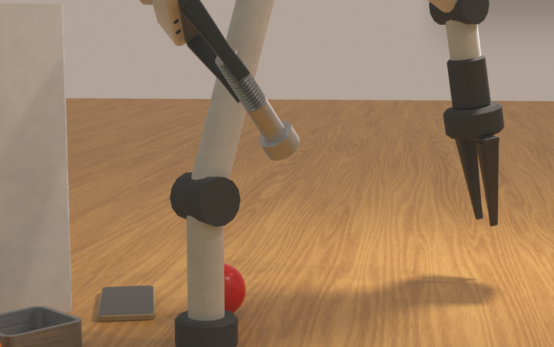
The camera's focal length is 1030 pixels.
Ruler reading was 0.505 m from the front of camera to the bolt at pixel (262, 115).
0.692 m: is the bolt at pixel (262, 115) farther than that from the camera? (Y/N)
N
